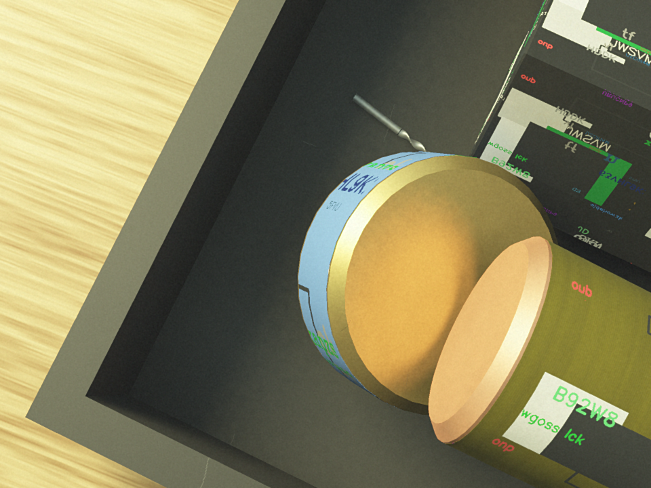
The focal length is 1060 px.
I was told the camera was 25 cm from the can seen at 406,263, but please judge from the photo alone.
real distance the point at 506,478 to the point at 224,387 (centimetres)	11
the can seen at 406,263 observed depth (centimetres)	33
